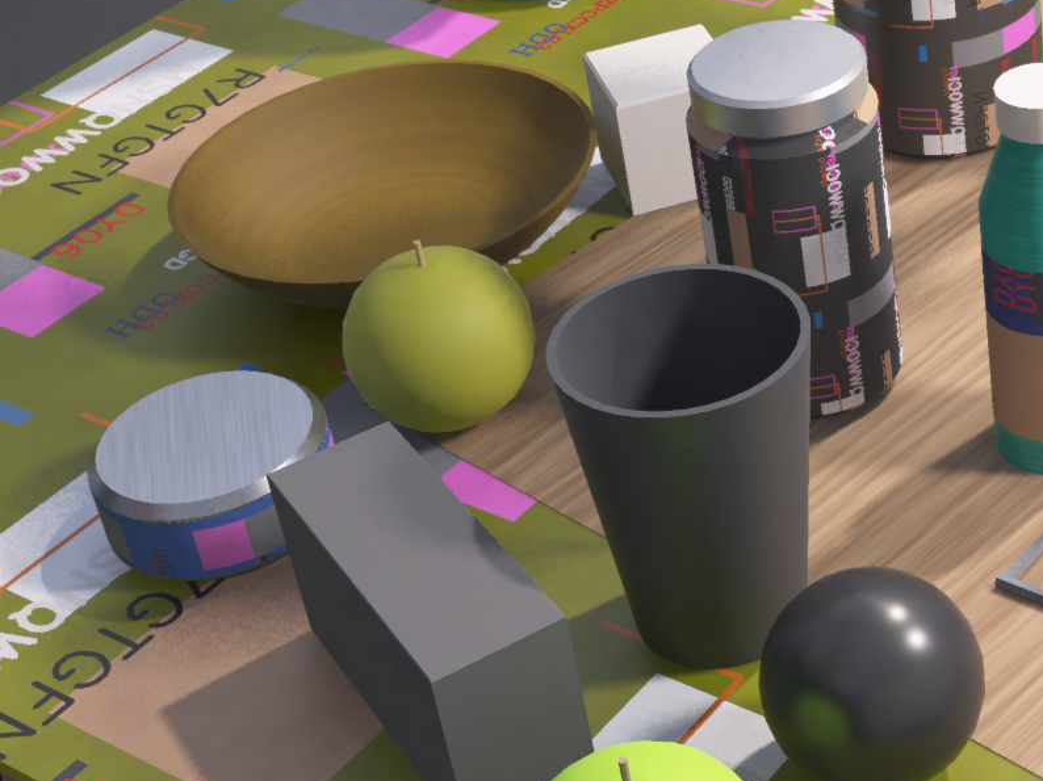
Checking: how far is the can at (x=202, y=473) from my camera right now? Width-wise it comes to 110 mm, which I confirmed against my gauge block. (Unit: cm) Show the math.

Actual span ≈ 11.0 cm, as given
Opposite edges: (100, 514), (332, 437)
Span in the image = sqrt((332 - 100)^2 + (514 - 437)^2) = 244 px
Focal length ≈ 2330 px
Depth = focal length * actual span / span in the image = 2330 * 11.0 / 244 = 105.0 cm
